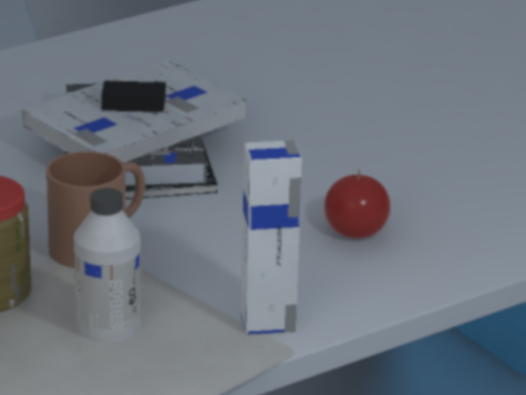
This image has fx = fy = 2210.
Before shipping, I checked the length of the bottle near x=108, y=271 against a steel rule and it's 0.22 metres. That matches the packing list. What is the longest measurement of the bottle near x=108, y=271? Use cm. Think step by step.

Actual size = 22.0 cm (from the question)
No estimate is needed, so the answer is 22.0 cm.
